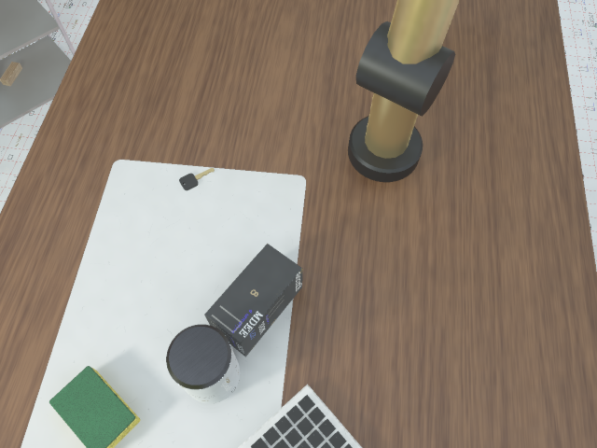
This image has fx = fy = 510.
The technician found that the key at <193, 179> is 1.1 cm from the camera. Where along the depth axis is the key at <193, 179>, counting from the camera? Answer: That 1.1 cm doesn't fit this picture. I'd estimate 81.4 cm.
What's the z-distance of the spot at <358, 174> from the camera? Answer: 82.5 cm.
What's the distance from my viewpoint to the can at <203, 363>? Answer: 57.5 cm.
